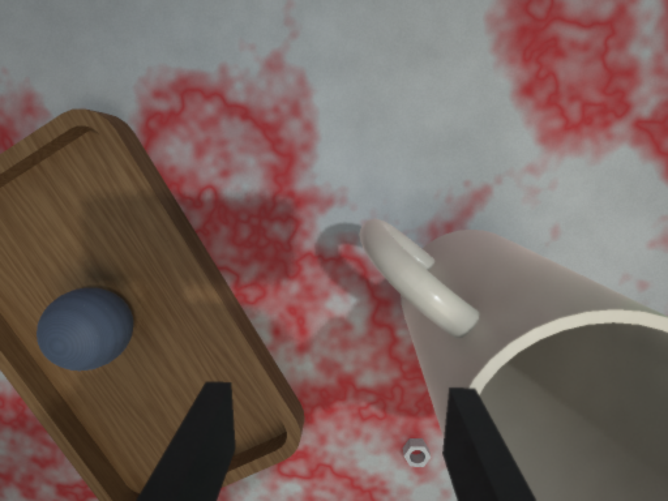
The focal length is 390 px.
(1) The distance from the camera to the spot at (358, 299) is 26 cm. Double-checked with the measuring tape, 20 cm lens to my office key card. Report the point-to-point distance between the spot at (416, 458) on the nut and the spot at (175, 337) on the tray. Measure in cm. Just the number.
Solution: 19.3
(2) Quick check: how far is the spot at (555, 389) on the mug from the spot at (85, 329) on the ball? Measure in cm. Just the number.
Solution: 25.7
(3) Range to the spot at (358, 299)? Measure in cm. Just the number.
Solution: 26
